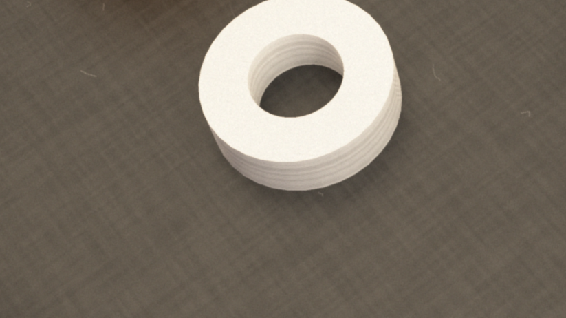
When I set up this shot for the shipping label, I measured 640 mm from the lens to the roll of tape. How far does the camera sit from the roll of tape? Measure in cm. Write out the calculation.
Depth = 64.0 cm (from the question)
So the depth is 64.0 cm.
